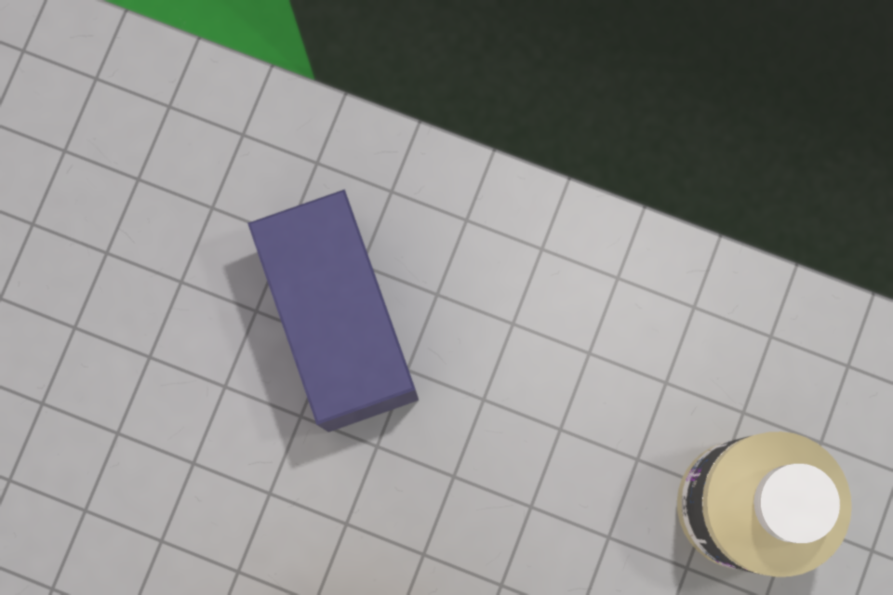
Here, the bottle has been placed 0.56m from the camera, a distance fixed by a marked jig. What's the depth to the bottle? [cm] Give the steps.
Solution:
Distance from the camera = 56.0 cm (as stated)
No estimate is needed, so the answer is 56.0 cm.
